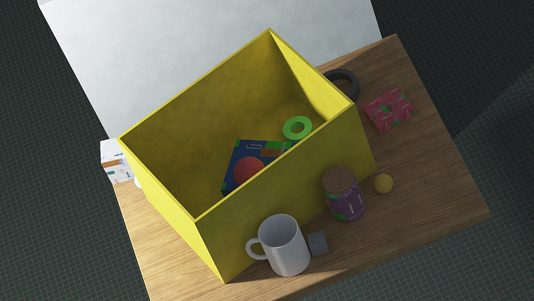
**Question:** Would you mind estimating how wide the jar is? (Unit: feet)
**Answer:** 0.2

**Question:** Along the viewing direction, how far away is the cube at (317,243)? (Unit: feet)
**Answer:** 11.1

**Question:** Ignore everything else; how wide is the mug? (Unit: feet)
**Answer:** 0.4

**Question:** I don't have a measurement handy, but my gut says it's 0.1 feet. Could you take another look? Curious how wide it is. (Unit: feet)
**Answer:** 0.4

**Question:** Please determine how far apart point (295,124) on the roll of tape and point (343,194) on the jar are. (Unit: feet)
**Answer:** 1

